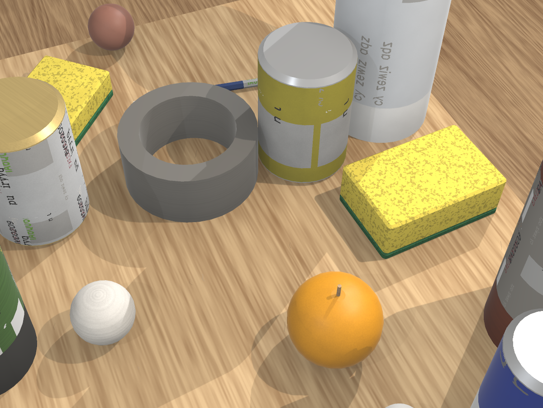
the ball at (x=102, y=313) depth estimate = 51.9 cm
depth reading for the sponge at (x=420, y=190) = 59.1 cm
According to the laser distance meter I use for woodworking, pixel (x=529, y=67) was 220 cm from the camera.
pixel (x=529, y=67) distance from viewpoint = 220 cm
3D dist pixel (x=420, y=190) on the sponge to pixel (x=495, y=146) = 147.9 cm
